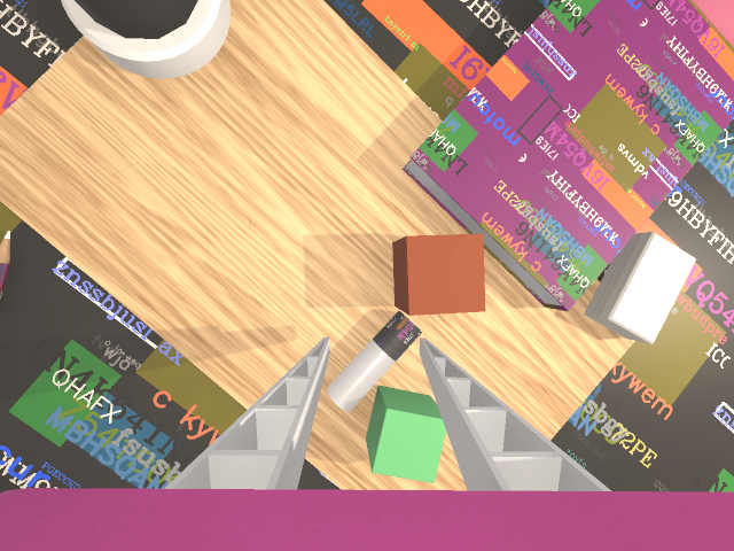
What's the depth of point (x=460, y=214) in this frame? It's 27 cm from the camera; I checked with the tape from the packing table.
27 cm, as you mentioned.
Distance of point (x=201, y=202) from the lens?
The camera is 26 cm from point (x=201, y=202).
